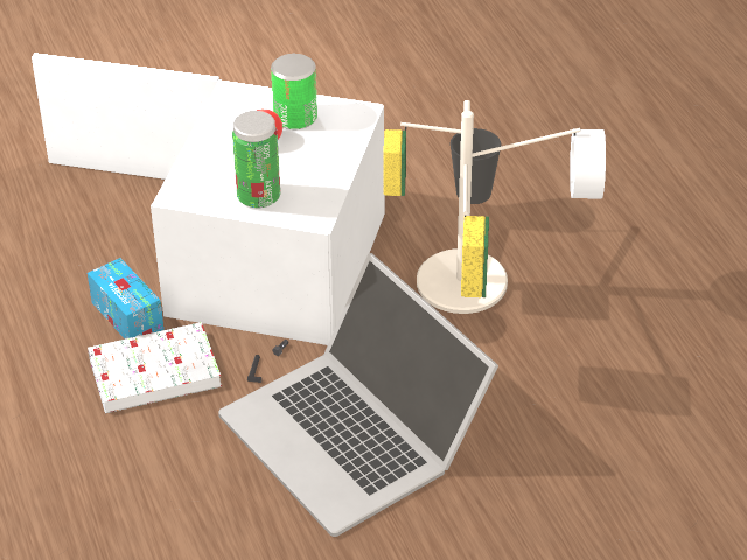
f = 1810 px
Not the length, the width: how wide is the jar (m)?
0.07 m

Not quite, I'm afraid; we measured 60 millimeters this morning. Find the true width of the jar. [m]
0.06 m

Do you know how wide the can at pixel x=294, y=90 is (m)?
0.06 m

